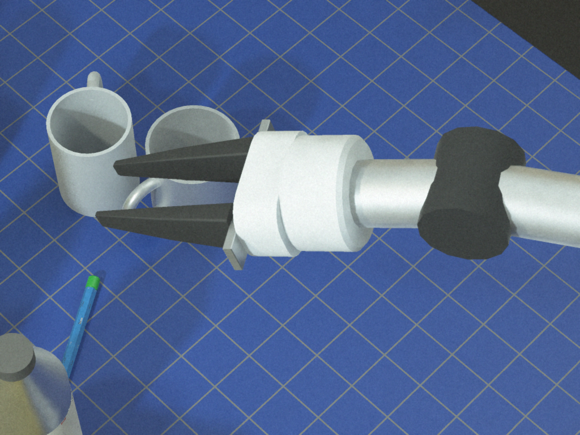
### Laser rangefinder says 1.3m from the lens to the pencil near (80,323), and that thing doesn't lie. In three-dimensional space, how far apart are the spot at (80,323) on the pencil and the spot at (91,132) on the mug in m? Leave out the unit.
0.172

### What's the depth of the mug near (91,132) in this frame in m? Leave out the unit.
1.371

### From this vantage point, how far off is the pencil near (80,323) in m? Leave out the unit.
1.3

